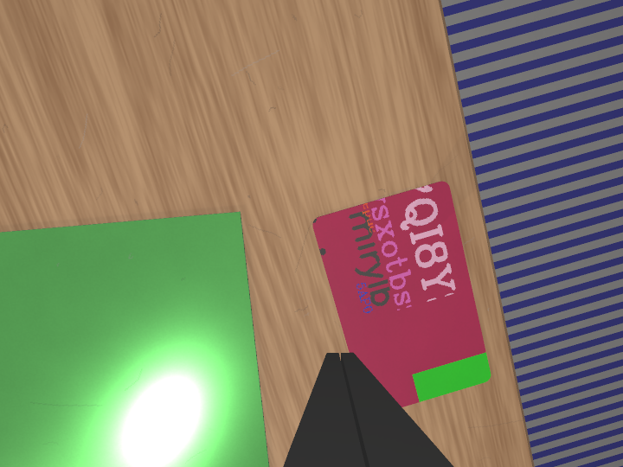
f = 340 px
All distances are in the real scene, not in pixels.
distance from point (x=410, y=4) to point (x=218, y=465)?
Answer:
7.5 in
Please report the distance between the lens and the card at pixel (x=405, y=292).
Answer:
5.2 in
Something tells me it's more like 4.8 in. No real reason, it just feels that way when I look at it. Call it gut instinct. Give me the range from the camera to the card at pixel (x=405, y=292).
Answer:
5.2 in
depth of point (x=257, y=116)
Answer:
4.8 in
